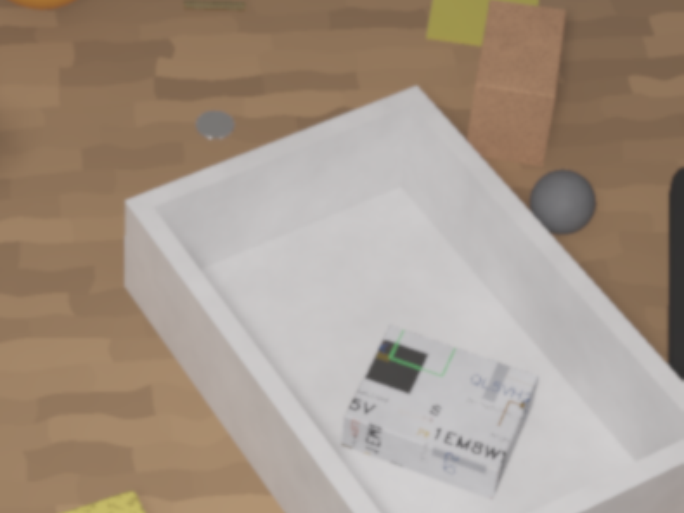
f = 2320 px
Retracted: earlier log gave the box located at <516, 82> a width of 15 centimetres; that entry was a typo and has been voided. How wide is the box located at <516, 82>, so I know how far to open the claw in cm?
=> 5cm.
